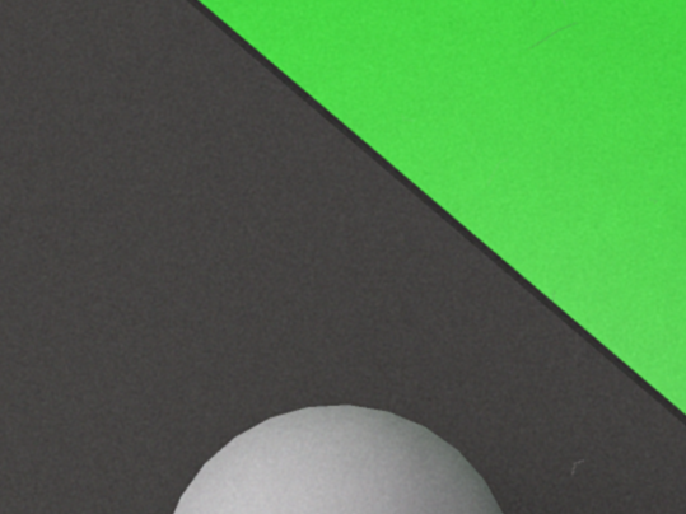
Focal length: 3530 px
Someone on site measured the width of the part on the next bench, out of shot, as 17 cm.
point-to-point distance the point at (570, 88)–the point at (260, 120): 97.1 cm
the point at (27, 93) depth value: 72.7 cm
